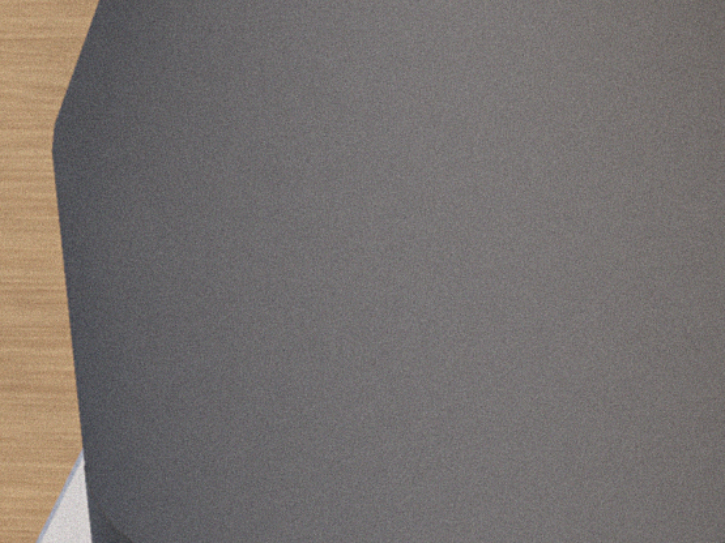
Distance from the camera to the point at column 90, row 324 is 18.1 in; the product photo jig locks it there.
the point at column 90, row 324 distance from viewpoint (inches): 18.1
